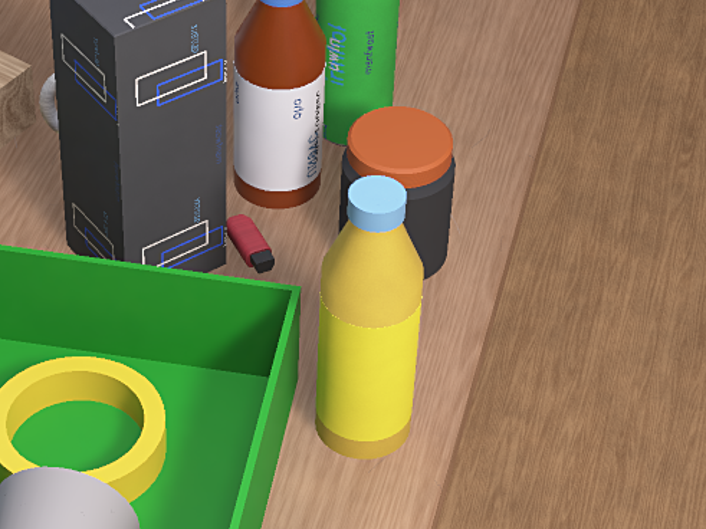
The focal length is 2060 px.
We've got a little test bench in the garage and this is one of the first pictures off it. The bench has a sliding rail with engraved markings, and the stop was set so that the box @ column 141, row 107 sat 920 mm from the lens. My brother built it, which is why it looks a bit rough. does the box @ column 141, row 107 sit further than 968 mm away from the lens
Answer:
no
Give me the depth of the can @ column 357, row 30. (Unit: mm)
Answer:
~1038 mm
